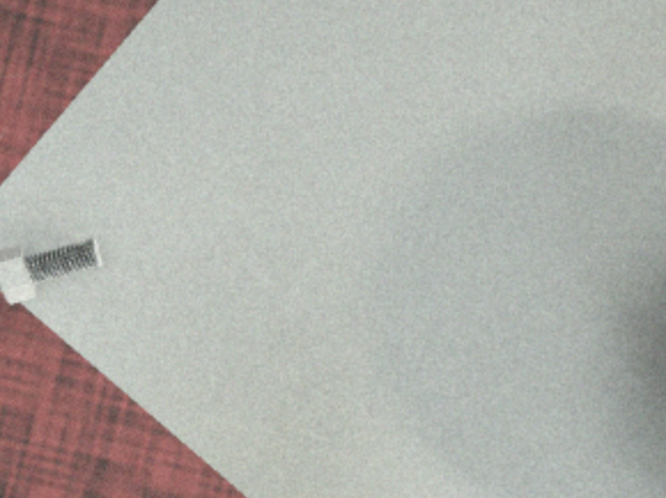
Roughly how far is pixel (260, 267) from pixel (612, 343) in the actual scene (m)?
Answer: Roughly 0.118 m
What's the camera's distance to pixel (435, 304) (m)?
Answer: Roughly 0.386 m
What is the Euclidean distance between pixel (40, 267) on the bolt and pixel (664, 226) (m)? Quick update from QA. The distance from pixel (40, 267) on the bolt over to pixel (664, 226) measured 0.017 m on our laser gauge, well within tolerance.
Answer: About 0.206 m, going by the photo. Is 0.017 m a typo?
